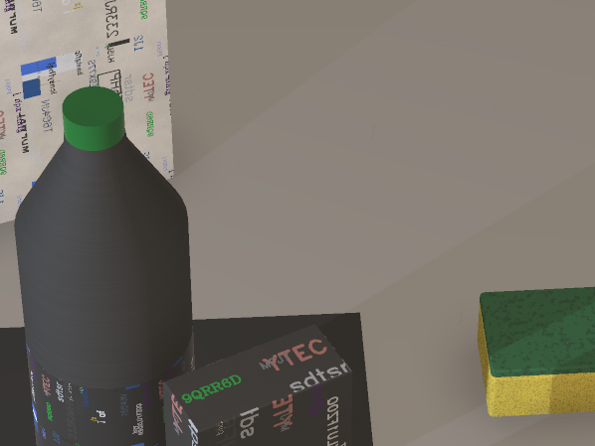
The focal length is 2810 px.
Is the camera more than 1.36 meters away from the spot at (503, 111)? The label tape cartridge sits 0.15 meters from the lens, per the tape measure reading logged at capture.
yes
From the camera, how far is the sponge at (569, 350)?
1.63 meters
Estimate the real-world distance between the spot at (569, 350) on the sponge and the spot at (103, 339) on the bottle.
0.33 meters
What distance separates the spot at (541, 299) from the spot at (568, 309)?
0.02 meters
